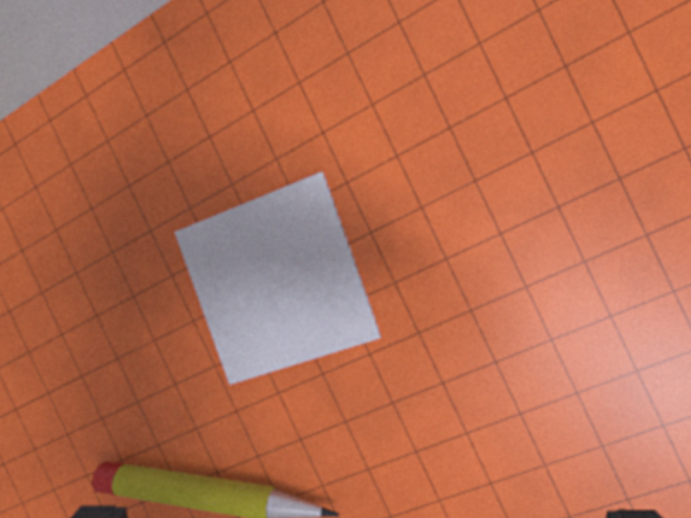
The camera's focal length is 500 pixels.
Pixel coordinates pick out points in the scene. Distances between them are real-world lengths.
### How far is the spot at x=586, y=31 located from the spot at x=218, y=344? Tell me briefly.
My estimate is 23.7 cm.

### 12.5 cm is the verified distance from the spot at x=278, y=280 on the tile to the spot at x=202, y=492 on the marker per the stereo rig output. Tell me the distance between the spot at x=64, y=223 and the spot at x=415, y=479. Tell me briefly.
24.8 cm

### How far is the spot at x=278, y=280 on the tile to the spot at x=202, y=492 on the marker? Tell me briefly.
No need to estimate: it's 12.5 cm.

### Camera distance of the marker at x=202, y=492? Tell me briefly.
26.7 cm from the camera.

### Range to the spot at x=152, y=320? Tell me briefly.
28.5 cm from the camera.

